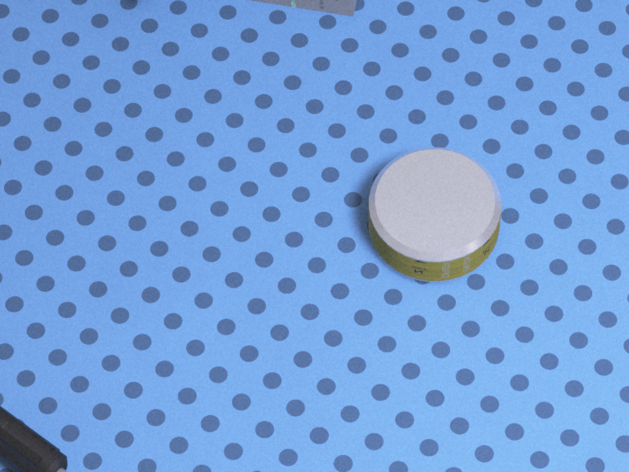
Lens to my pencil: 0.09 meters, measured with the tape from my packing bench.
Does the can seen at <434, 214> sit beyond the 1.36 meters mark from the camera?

yes

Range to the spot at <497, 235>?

roughly 1.71 meters

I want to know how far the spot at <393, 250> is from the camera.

roughly 1.69 meters

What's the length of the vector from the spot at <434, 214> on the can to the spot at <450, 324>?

roughly 0.07 meters

